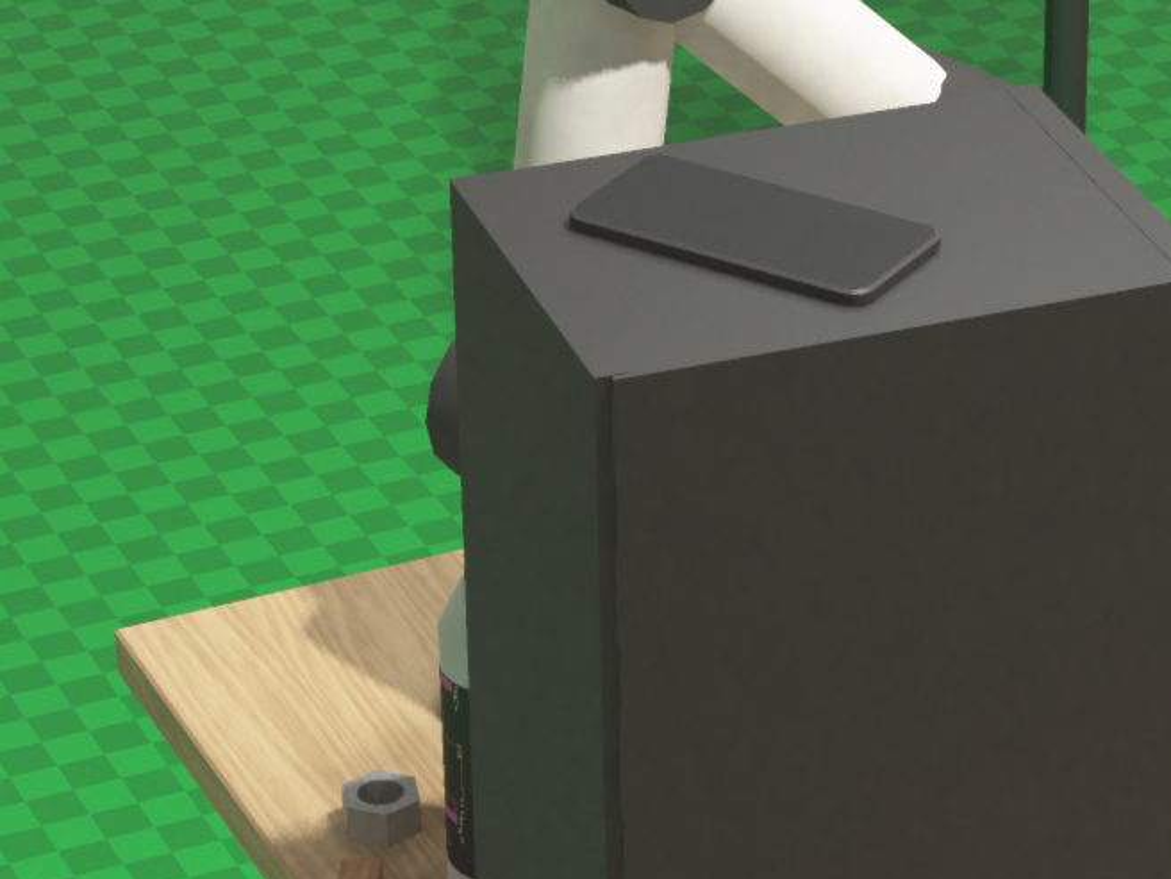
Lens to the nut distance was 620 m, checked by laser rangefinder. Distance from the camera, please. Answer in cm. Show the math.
620 m can't be right, so I'll go by the picture.
True size ≈ 4.0 cm
Opposite edges: (343, 808), (420, 808)
Apparent size = 420 - 343 = 77 px
Focal length ≈ 5340 px
Depth = focal length × true size / apparent size = 5340 × 4.0 / 77 = 277.4 cm
